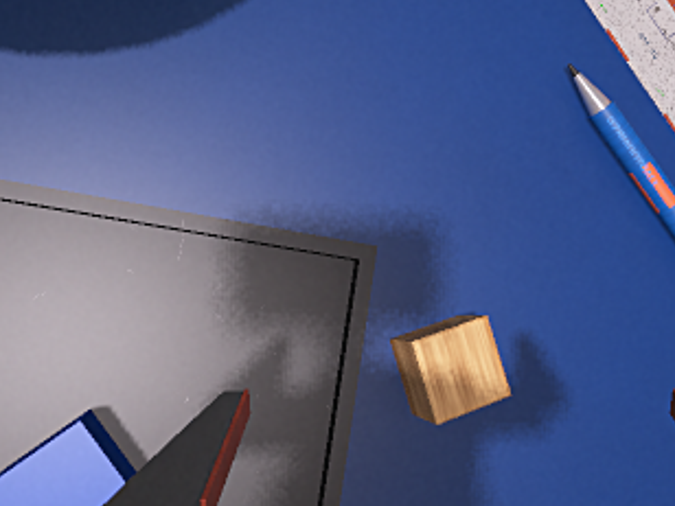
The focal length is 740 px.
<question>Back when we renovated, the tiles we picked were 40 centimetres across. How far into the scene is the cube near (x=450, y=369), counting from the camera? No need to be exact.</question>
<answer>23 centimetres</answer>
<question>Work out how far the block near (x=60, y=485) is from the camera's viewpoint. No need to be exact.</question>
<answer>21 centimetres</answer>
